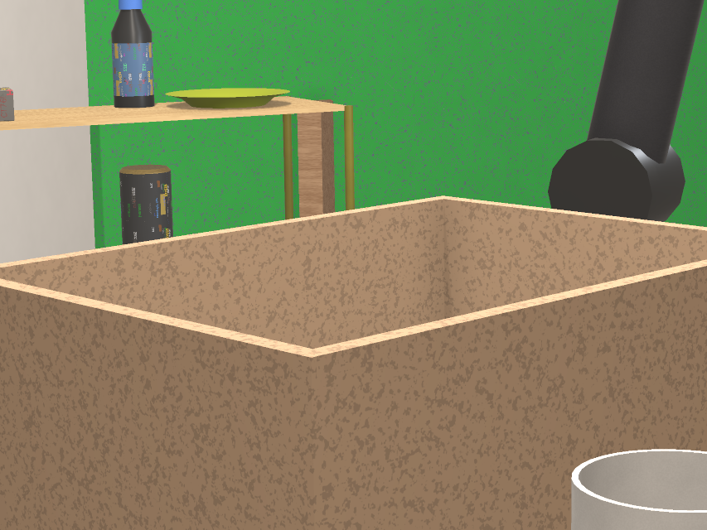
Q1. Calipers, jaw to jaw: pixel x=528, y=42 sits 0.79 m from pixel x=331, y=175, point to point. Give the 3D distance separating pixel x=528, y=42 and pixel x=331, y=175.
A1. 0.79 m

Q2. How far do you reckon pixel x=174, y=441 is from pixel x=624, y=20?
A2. 0.848 m

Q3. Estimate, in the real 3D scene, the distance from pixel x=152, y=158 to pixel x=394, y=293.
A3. 3.266 m

